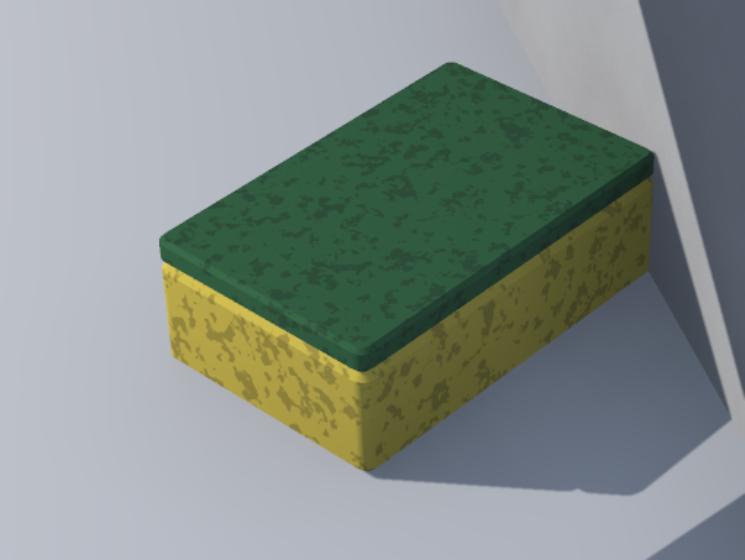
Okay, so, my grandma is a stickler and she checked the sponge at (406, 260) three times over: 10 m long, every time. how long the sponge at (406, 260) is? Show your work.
10 m can't be right, so I'll go by the picture.
Depth ≈ 49.6 cm
Edge pixels: (222, 386), (586, 121)
Size in the image = √((586 - 222)² + (386 - 121)²) = 450 px
Focal length ≈ 2320 px
Actual size = depth × size in the image / focal length = 49.6 × 450 / 2320 = 9.6 cm
